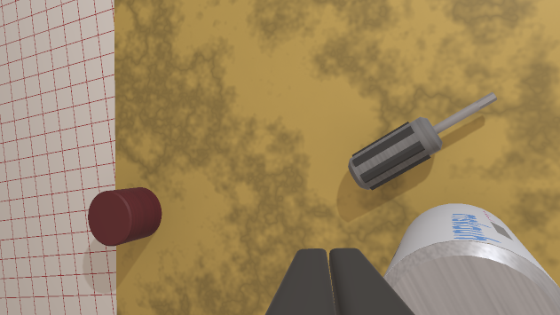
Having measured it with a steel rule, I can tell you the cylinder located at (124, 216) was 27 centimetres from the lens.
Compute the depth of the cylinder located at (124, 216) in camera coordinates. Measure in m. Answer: 0.27 m
